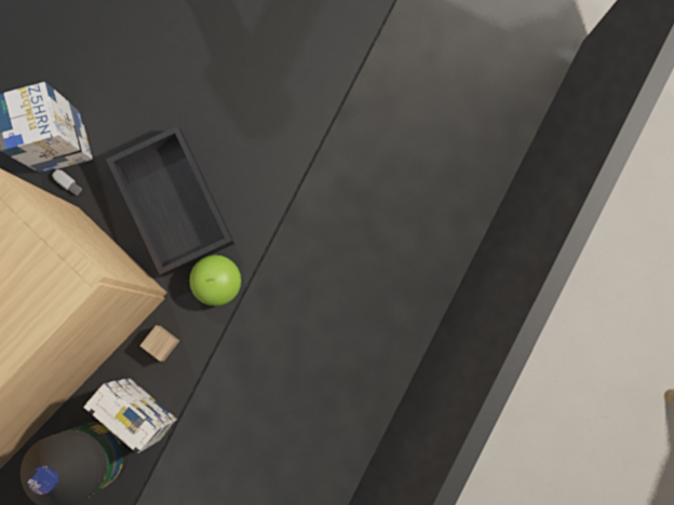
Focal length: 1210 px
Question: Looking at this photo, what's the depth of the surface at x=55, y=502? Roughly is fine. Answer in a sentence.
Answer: The surface at x=55, y=502 sits about 1.4 m away.

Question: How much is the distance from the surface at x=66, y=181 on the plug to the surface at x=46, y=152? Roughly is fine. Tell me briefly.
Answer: approx 0.1 m

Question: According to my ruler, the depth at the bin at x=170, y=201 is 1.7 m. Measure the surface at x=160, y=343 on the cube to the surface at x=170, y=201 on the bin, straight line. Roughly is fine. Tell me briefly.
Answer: 0.2 m

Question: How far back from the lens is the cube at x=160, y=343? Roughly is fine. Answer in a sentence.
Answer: It's 1.7 m away.

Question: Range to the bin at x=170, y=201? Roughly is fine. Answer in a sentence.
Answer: No need to estimate: it's 1.7 m.

